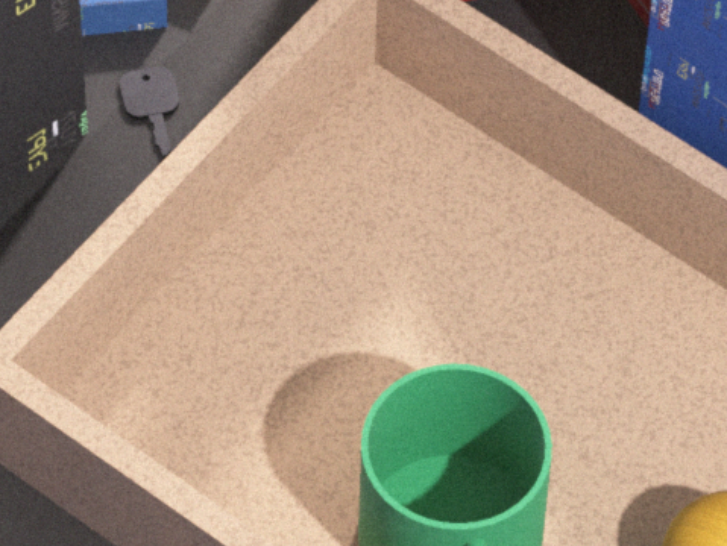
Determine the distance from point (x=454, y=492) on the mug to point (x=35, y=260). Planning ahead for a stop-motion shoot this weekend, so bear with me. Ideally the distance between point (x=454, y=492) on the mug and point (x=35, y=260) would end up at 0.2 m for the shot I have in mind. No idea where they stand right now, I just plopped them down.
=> 0.24 m
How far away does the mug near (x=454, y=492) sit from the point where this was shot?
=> 2.12 m
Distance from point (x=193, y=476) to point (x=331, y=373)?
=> 0.09 m
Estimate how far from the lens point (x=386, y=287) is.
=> 2.18 m
